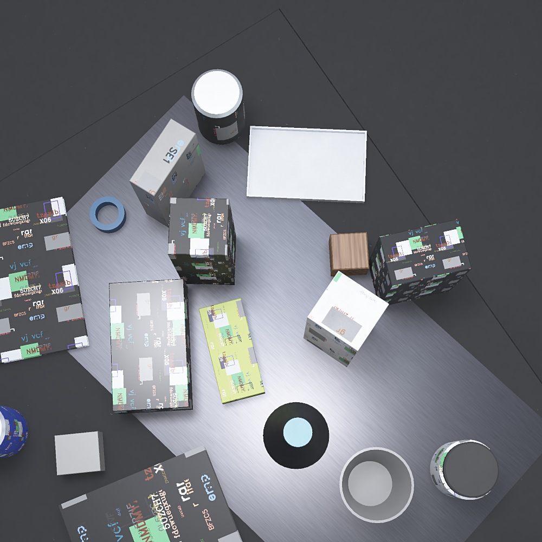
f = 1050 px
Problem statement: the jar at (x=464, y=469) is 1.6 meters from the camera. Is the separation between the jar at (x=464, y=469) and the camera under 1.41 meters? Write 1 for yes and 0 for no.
0
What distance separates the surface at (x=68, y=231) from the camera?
1.81 meters
